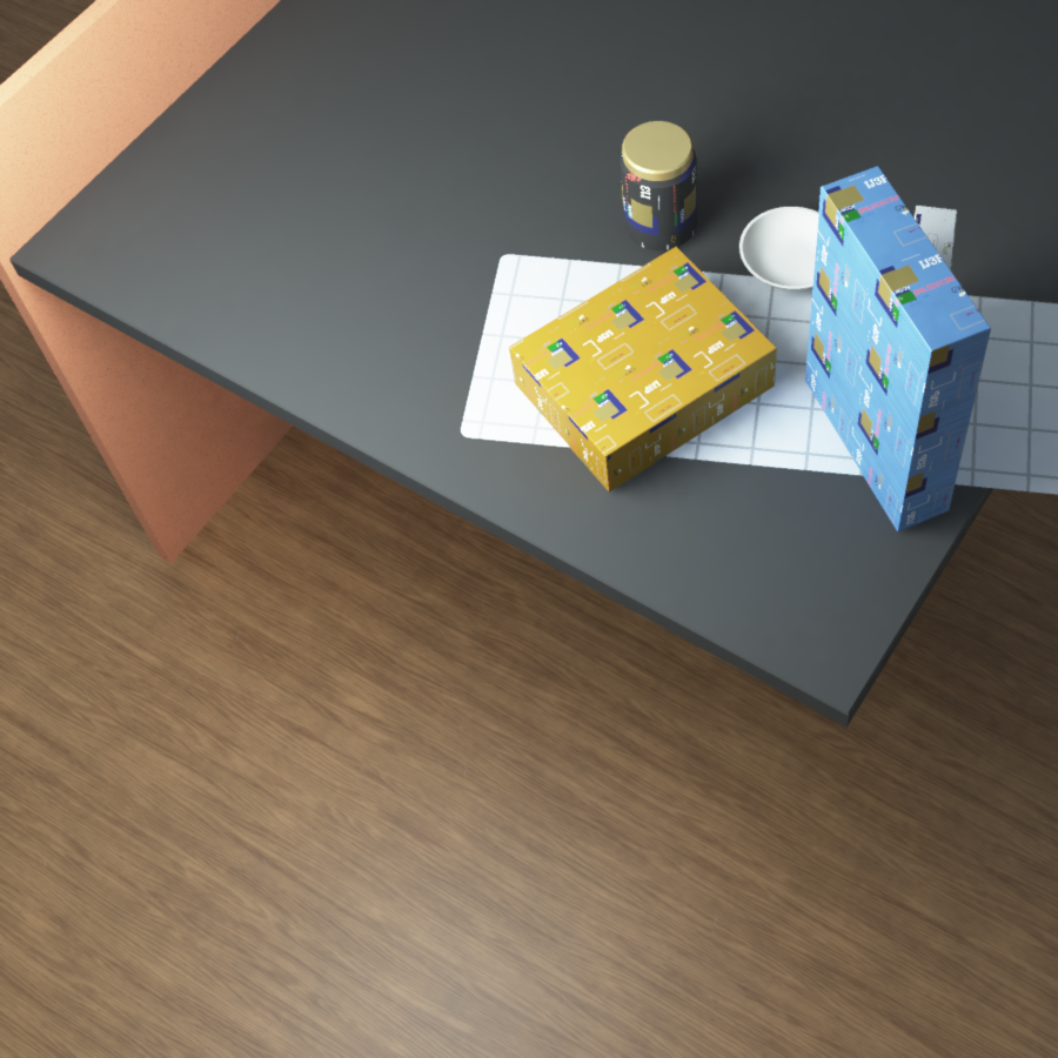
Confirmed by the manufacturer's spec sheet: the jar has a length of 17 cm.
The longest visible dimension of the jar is 17 cm.
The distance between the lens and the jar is 216 cm.
